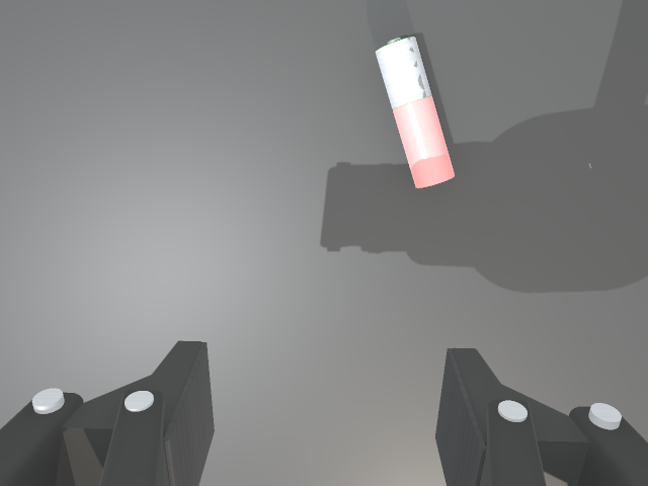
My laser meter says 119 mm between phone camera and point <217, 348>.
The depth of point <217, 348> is 119 mm.
